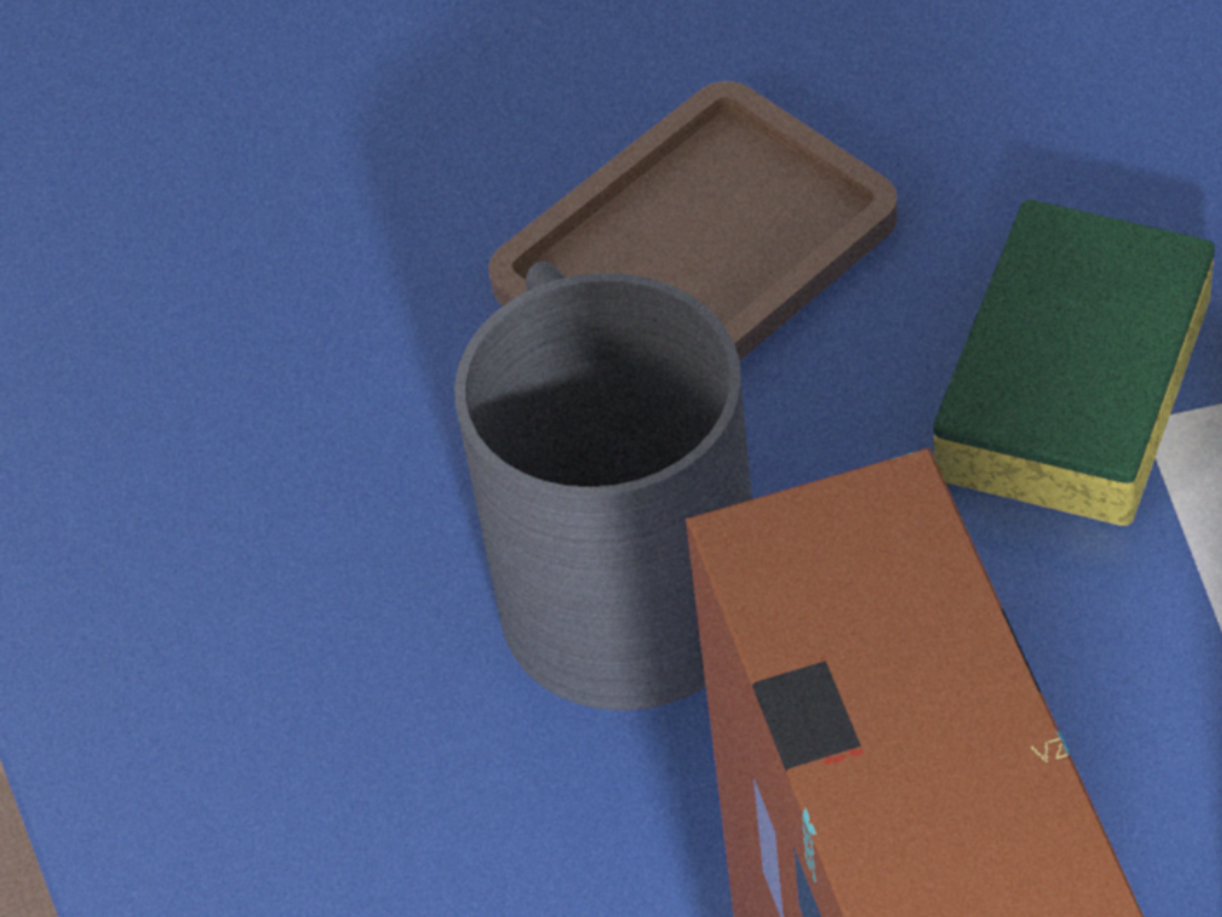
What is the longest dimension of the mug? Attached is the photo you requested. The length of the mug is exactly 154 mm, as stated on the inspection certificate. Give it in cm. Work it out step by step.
Physical size = 15.4 cm (given)
No estimate is needed, so the answer is 15.4 cm.
